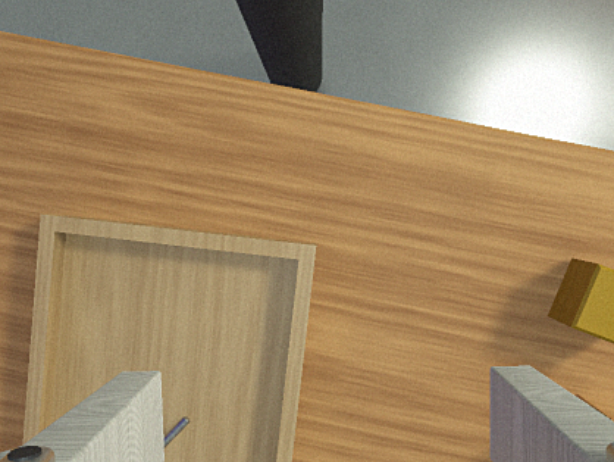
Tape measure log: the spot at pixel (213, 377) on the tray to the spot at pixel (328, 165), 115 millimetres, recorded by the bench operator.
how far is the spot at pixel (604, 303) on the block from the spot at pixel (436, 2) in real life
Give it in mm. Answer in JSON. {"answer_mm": 774}
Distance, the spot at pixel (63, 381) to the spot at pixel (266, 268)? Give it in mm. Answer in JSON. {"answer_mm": 114}
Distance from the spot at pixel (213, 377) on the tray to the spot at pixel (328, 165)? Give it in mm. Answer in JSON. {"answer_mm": 115}
